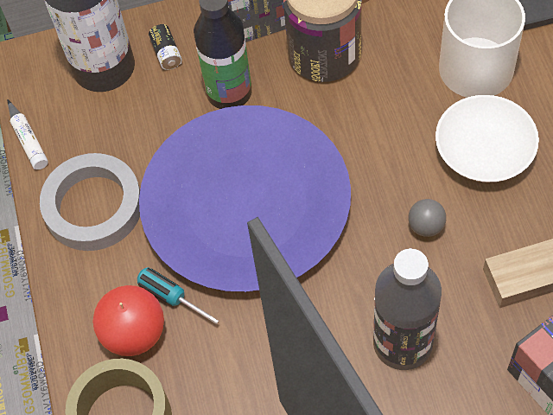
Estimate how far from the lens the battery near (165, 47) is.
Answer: 132.1 centimeters
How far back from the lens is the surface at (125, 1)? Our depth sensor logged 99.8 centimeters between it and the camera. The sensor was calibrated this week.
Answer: 99.8 centimeters
